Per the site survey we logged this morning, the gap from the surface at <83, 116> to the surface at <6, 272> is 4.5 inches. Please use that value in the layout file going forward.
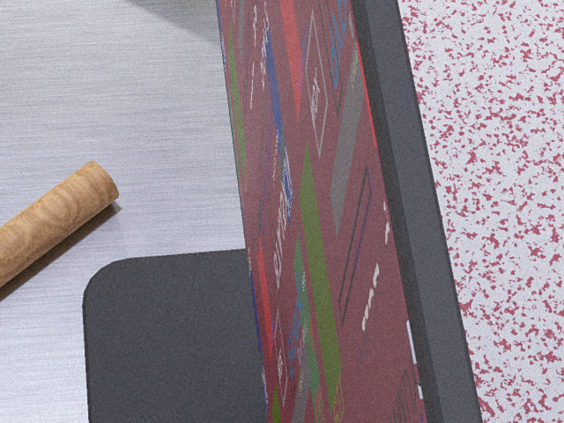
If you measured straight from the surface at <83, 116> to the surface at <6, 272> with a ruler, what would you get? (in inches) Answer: 4.5 inches
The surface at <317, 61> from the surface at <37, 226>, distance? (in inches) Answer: 15.4 inches
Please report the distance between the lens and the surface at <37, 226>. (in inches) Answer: 28.1 inches
